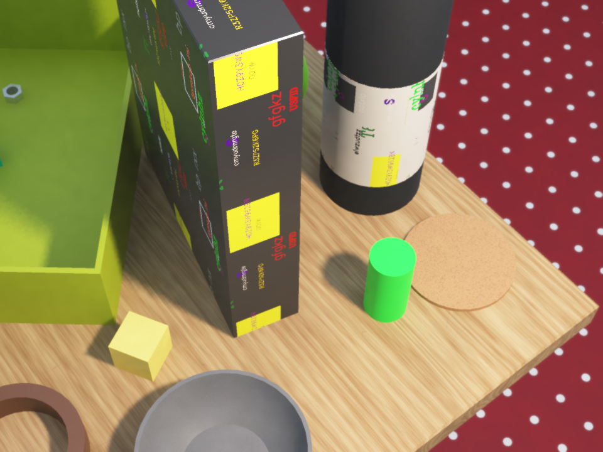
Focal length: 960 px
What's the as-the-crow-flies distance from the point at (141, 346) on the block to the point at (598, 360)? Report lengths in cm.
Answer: 96.6 centimetres
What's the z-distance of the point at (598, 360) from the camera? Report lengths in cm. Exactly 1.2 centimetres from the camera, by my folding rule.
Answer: I think there's been a mix-up: it looks like 146.7 centimetres, not 1.2 centimetres.
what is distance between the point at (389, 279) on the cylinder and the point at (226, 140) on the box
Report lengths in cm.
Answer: 20.2 centimetres
